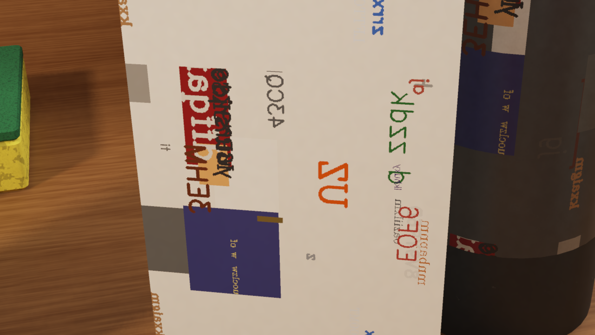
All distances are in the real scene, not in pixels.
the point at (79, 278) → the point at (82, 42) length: 0.28 meters
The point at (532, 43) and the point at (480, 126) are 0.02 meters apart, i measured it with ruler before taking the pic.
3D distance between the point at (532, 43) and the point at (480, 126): 0.02 meters
